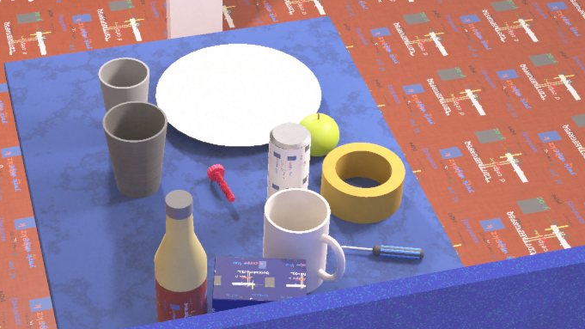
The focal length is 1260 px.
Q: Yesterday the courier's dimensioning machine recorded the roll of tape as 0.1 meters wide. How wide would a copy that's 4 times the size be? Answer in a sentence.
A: That comes to 0.4 meters.
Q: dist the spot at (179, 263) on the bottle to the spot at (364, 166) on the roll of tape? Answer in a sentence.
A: The 3D distance between the spot at (179, 263) on the bottle and the spot at (364, 166) on the roll of tape comes to 0.4 meters.
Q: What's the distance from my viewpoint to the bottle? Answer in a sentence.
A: The bottle is at a depth of 1.32 meters.
